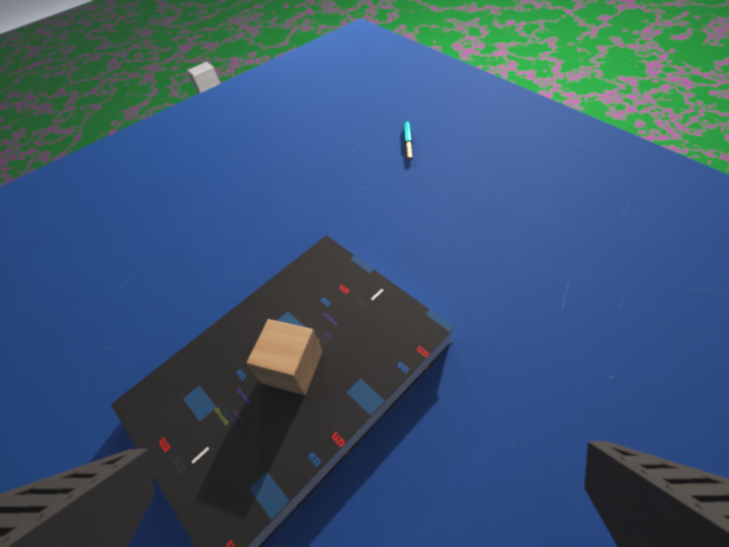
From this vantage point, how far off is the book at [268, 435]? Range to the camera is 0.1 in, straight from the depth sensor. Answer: Roughly 11.6 in. The 0.1 in figure must have the wrong number or unit.
